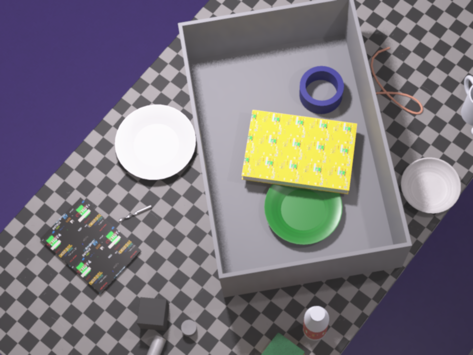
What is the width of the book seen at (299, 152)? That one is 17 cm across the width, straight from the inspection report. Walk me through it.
Physical size = 17.0 cm (given)
There's nothing to calculate: the width is 17.0 cm.
